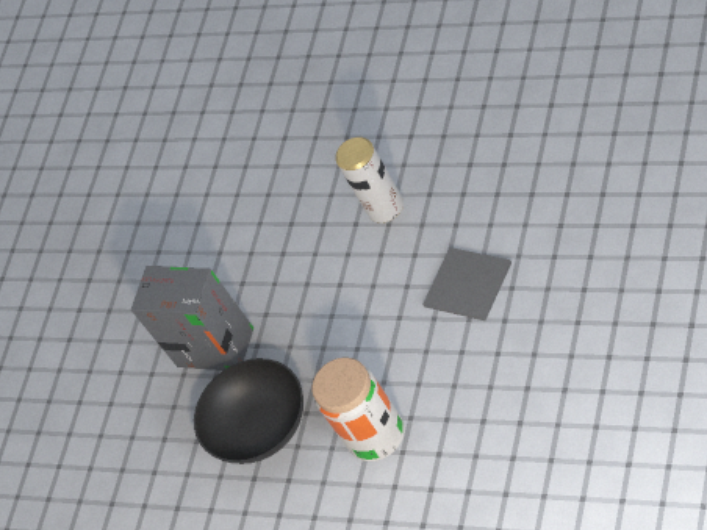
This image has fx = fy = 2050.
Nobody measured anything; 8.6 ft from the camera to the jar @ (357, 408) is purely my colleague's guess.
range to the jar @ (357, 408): 8.1 ft.
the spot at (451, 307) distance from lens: 8.7 ft.
